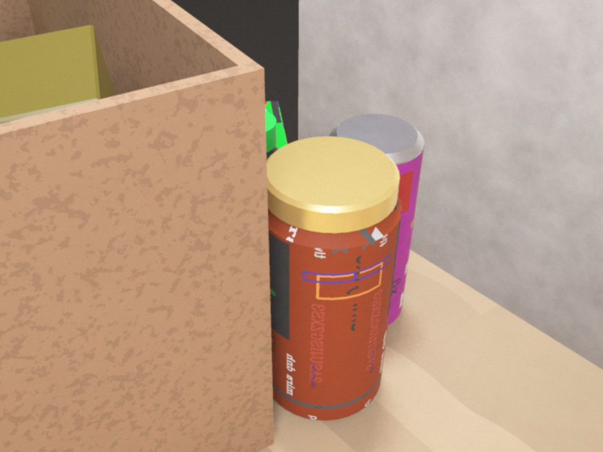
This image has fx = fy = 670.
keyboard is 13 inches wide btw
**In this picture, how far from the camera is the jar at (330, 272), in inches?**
12.2 inches.

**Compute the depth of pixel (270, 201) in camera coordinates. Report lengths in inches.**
12.1 inches.

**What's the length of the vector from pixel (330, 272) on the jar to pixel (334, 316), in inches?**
1.1 inches.

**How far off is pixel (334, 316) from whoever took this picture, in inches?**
12.9 inches.

